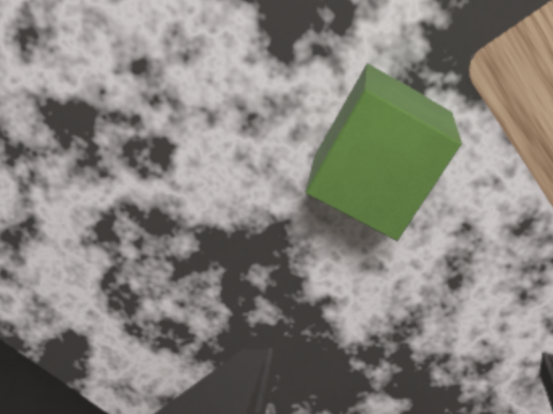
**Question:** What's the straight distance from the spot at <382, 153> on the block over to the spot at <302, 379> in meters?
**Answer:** 0.15 m

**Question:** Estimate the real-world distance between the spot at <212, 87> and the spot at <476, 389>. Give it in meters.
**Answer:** 0.198 m

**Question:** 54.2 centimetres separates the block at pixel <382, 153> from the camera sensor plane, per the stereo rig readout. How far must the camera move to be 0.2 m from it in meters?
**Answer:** 0.342 m

